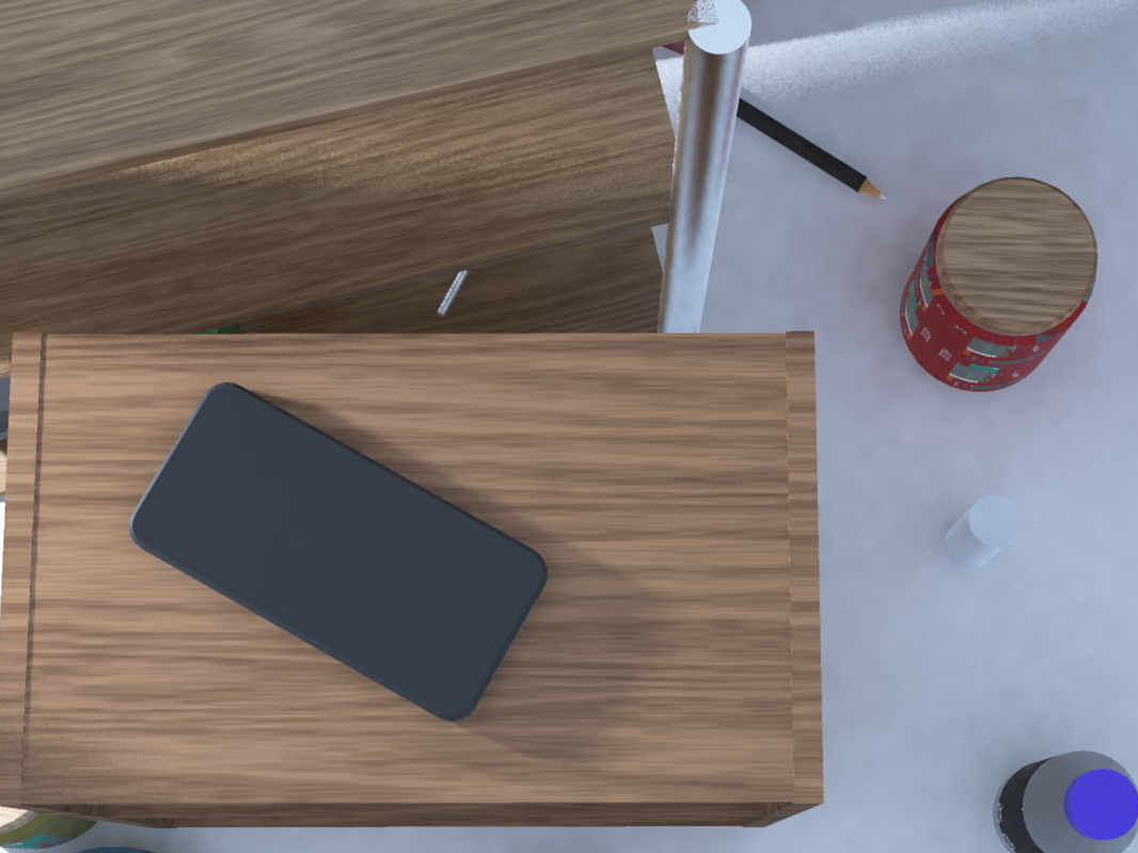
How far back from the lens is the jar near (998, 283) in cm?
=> 106.2 cm
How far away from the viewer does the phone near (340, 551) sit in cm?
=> 84.2 cm
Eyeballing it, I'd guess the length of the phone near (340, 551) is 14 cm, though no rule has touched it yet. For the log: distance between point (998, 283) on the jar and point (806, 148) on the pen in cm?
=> 17.2 cm
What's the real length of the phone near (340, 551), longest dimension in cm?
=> 14.1 cm
